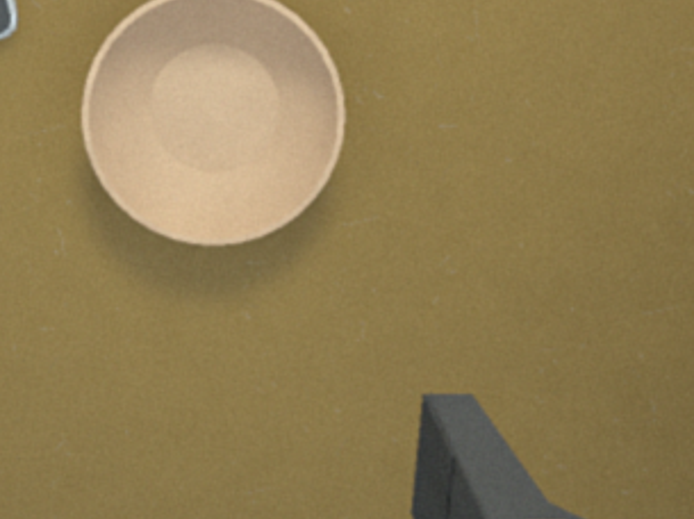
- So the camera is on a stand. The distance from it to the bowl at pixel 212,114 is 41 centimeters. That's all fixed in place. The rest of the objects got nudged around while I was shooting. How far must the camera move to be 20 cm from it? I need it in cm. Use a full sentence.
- That would be 21 cm.
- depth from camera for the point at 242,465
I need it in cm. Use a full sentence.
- The distance between the lens and the point at 242,465 is 48.6 cm.
